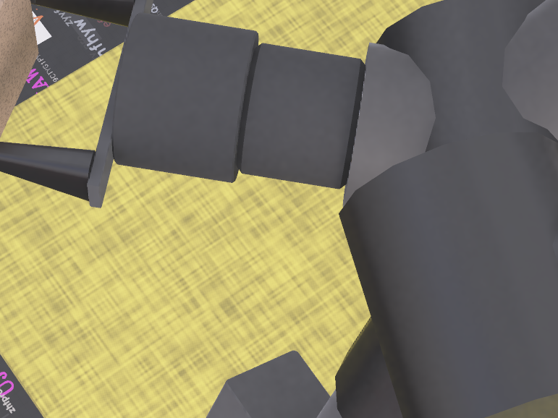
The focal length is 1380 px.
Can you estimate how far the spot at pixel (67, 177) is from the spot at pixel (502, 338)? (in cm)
They're about 29.1 centimeters apart.

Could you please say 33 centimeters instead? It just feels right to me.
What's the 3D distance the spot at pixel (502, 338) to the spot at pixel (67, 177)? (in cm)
Approximately 29.1 centimeters.

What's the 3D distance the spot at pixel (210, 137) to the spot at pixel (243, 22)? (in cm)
Around 44.2 centimeters.

